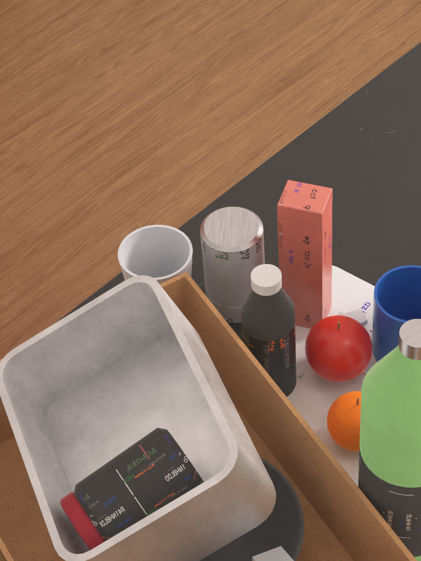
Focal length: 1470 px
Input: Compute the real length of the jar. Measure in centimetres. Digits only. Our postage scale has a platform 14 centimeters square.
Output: 11
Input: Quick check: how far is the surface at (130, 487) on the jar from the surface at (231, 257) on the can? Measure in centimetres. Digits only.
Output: 34
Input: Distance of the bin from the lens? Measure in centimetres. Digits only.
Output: 143
